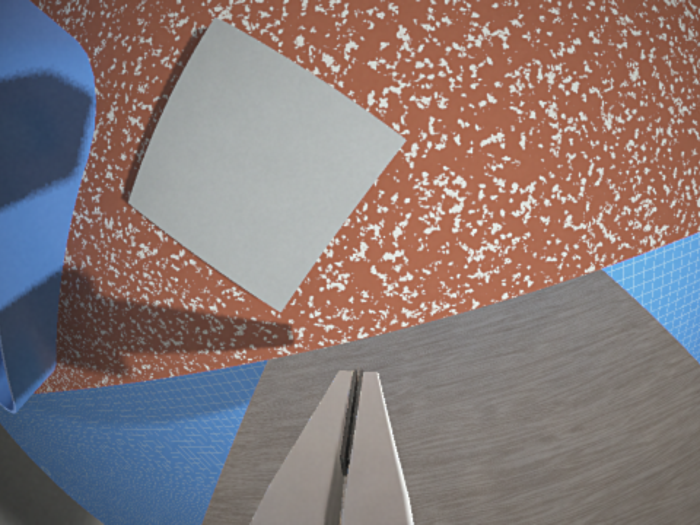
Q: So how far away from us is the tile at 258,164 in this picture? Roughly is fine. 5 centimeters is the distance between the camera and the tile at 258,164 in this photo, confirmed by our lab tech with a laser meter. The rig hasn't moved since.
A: 5 centimeters
